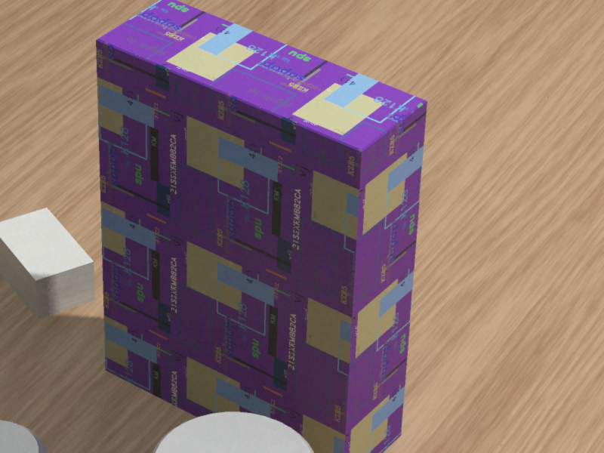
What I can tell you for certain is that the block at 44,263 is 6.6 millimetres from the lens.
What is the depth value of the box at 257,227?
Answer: 1091 millimetres or so.
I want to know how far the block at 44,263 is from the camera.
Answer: That 6.6 millimetres doesn't fit this picture. I'd estimate 1259 millimetres.
